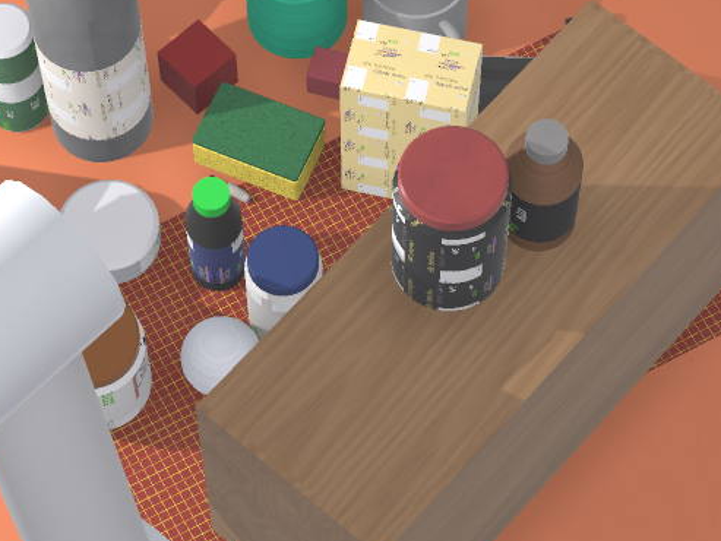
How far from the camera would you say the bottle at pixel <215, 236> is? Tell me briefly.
About 7.5 ft from the camera.
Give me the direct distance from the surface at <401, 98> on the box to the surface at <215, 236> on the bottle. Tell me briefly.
I get 0.6 ft.
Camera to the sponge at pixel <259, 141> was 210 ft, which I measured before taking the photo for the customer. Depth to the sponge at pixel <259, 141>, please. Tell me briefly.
I think there's been a mix-up: it looks like 7.9 ft, not 210 ft.
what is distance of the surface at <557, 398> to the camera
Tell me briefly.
Around 7 ft.
